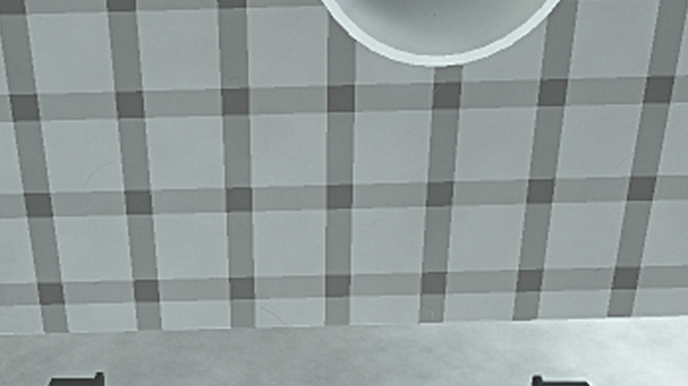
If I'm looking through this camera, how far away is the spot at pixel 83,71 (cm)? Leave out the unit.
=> 33.4
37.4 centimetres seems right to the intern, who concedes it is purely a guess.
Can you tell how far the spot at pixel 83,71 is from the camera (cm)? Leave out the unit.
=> 33.4
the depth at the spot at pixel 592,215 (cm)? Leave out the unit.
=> 38.6
